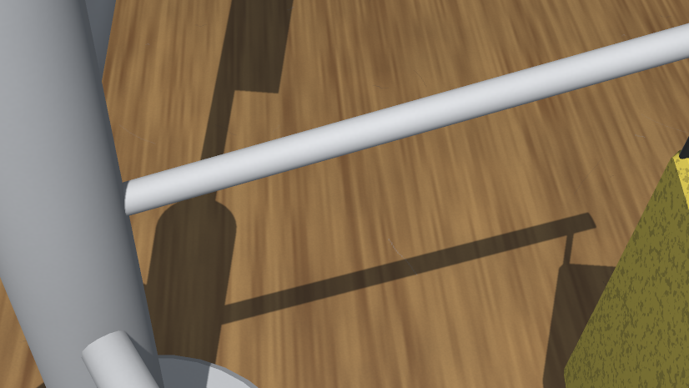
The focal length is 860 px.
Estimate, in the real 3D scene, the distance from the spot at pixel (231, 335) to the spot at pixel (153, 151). 10.6 cm
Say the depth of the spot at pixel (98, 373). 17.1 cm
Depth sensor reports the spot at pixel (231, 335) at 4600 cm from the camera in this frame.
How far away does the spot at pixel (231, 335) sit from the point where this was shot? Roughly 33.6 cm. The 4600 cm figure must have the wrong number or unit.
